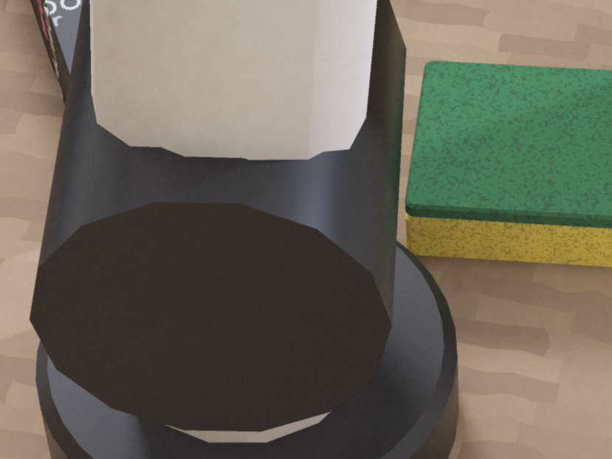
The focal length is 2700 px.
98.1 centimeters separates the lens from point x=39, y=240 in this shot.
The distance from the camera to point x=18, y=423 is 92.5 centimeters.
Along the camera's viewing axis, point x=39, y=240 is 98.1 centimeters out.
